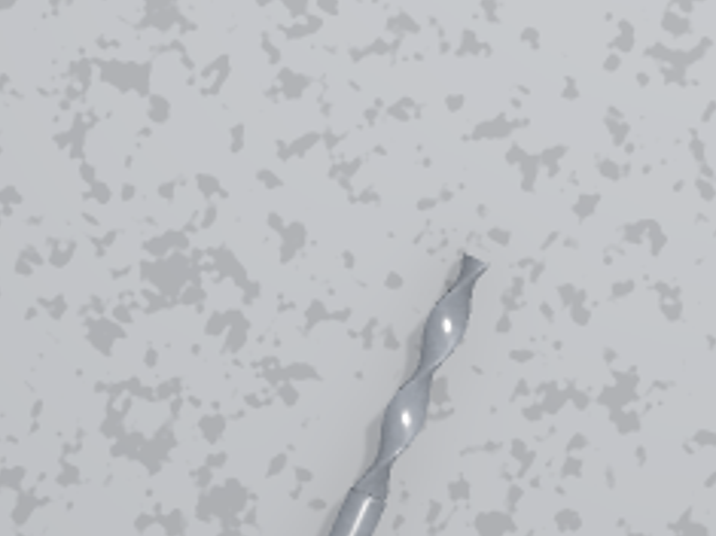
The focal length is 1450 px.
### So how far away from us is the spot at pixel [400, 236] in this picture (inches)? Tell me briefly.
The distance from the camera to the spot at pixel [400, 236] is 7.3 inches.

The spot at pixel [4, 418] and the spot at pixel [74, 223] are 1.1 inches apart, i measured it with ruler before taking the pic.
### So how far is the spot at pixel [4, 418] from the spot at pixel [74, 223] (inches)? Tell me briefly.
The spot at pixel [4, 418] and the spot at pixel [74, 223] are 1.1 inches apart.

